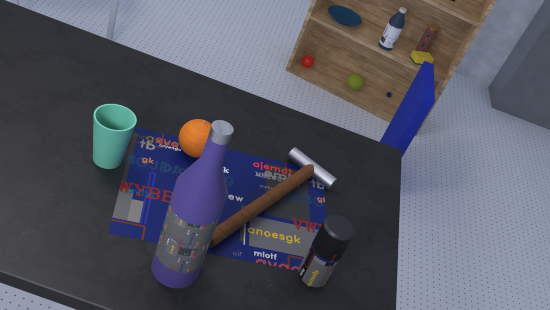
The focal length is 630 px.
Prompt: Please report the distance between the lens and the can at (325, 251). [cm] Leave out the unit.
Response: 101.5

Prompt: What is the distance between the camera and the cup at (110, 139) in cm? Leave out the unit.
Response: 107.8

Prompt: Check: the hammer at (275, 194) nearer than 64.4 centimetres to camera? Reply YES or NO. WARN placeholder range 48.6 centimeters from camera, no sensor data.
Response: NO

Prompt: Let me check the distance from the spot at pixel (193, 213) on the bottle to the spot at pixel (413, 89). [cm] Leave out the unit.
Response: 173.7

